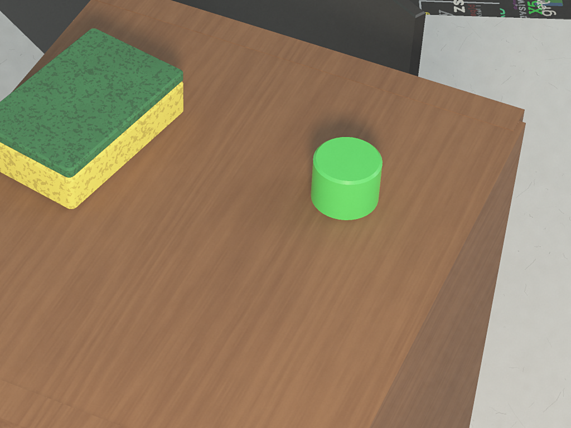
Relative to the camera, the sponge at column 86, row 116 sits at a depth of 79cm.
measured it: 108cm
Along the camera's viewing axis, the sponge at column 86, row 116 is 108cm out.
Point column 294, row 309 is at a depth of 102.1cm.
